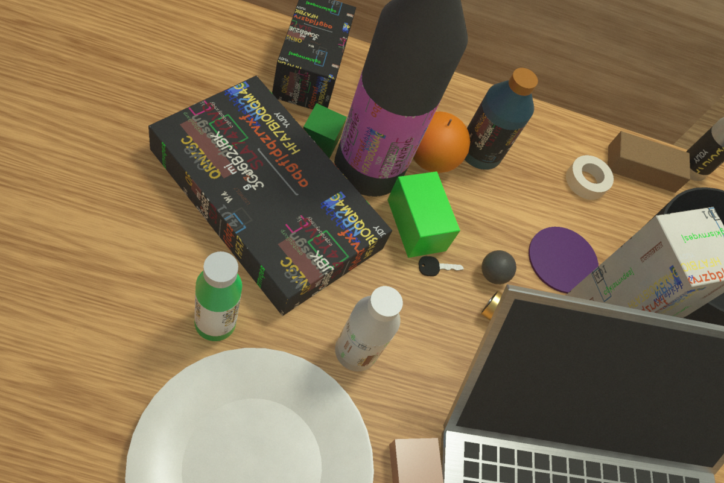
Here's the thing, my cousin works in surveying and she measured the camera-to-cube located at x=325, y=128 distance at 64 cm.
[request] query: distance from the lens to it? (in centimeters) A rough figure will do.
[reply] 64 cm
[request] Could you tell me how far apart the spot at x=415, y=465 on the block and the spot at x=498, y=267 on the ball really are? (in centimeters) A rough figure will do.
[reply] around 19 cm
